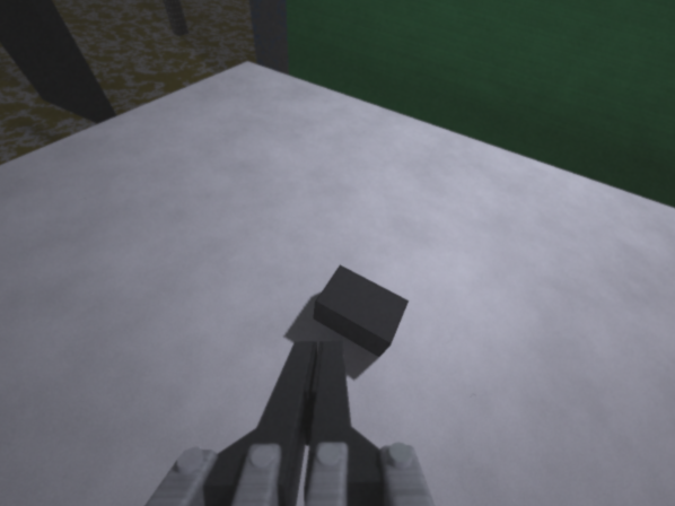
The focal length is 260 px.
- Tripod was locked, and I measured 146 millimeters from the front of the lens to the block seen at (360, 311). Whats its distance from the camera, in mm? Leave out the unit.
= 146
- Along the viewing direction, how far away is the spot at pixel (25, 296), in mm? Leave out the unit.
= 158
